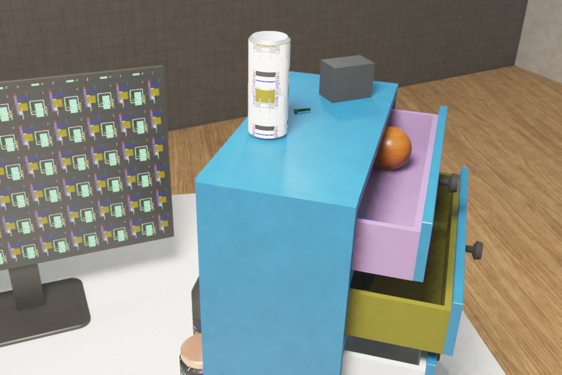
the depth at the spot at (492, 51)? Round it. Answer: 4.73 metres.
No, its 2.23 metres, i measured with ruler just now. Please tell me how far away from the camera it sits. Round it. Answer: 2.23 metres.
